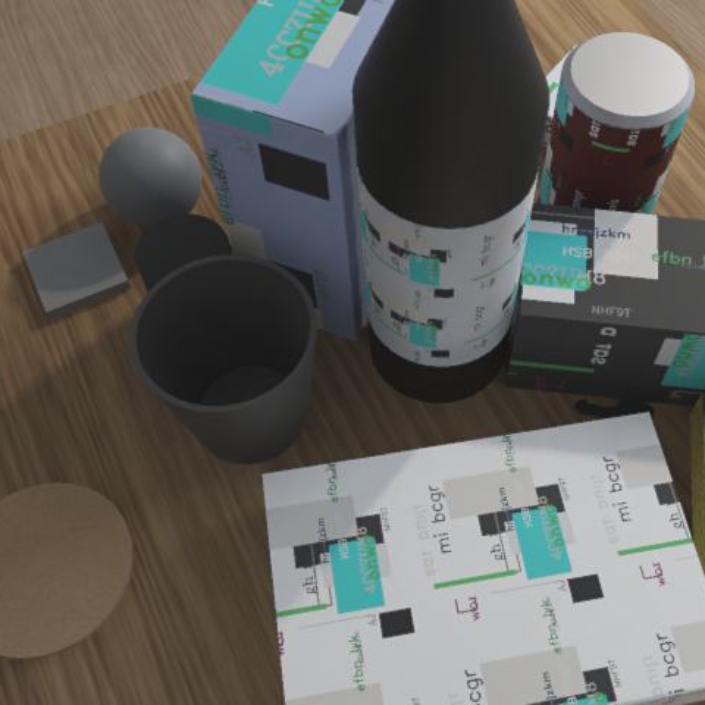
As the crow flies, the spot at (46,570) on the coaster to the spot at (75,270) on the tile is 17.2 cm.
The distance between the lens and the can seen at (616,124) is 44.2 cm.
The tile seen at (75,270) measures 4.6 cm across.
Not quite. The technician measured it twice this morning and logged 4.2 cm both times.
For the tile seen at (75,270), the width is 4.2 cm.
